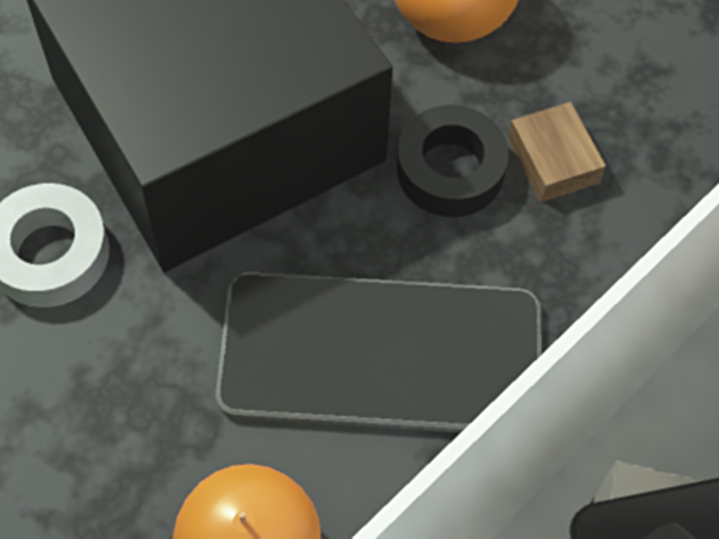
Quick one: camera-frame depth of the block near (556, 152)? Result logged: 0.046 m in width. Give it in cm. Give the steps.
Physical span ≈ 4.6 cm (as stated)
Edge pixels: (523, 167), (588, 134)
Apparent span = √((588 - 523)² + (167 - 134)²) = 73 px
Focal length ≈ 1280 px
Depth = focal length × physical span / apparent span = 1280 × 4.6 / 73 = 80.7 cm
